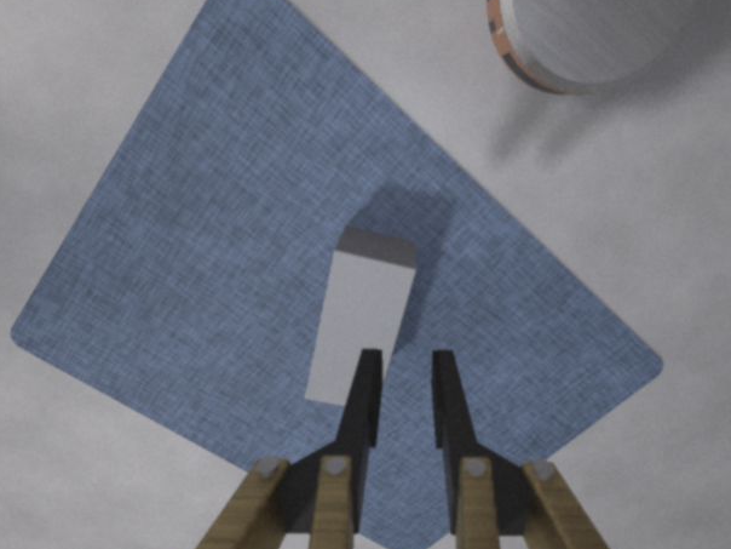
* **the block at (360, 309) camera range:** 20.6cm.
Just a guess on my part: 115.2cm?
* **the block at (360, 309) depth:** 20.6cm.
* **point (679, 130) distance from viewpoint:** 19.9cm.
